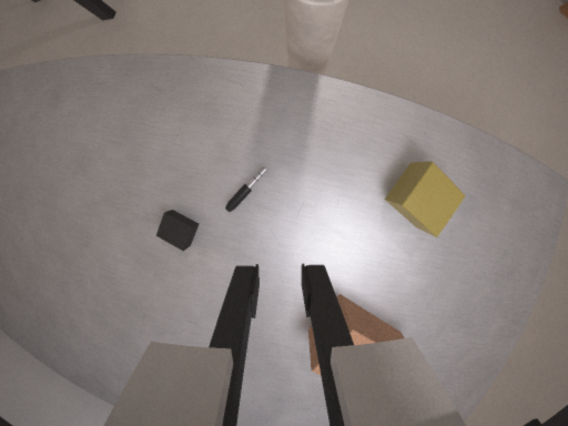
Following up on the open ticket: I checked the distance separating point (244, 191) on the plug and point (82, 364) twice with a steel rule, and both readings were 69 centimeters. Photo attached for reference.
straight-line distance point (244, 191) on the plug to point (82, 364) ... 69 centimeters
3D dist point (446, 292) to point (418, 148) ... 28 centimeters
